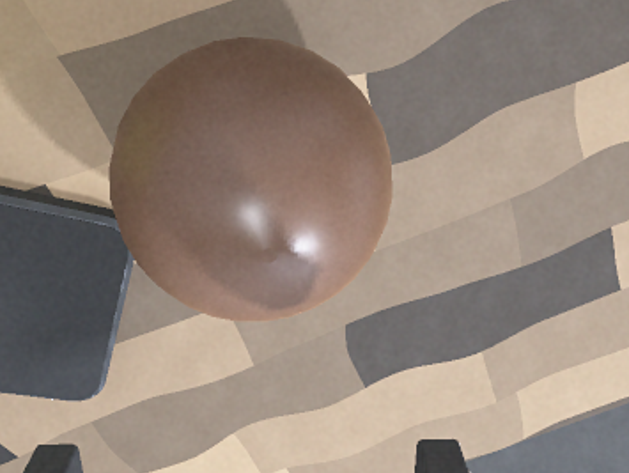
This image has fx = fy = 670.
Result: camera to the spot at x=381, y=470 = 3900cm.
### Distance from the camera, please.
Roughly 27.5cm. The 3900cm figure must have the wrong number or unit.

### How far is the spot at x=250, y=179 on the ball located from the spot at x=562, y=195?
13cm.

